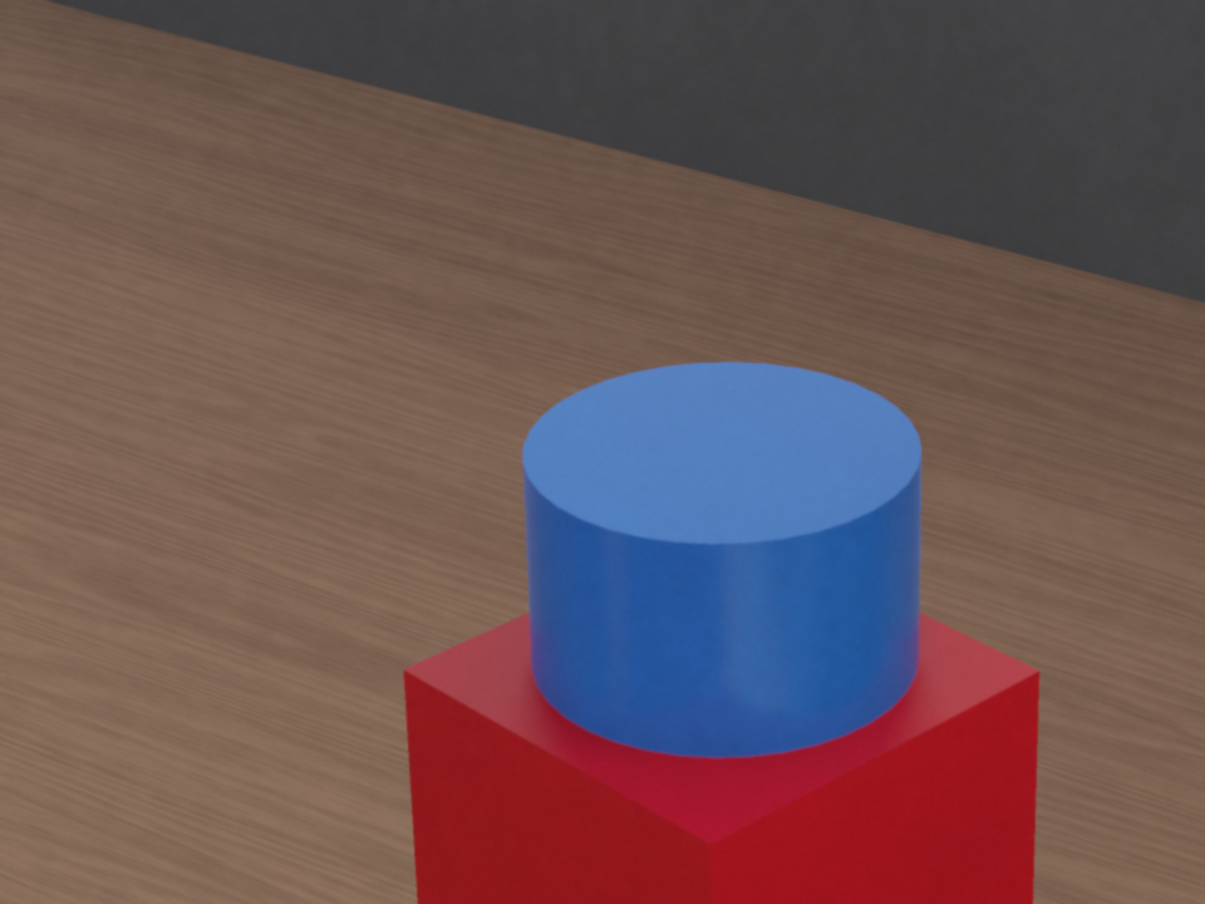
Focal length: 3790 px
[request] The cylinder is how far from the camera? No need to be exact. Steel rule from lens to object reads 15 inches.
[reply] 15 inches
